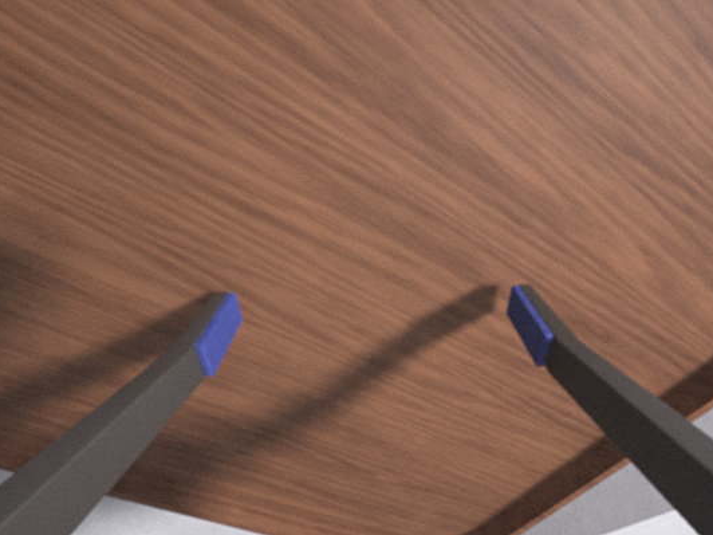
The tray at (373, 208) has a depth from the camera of 0.107 m.
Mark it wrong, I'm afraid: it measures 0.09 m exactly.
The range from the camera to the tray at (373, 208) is 0.09 m.
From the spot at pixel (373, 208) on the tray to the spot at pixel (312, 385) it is 0.069 m.
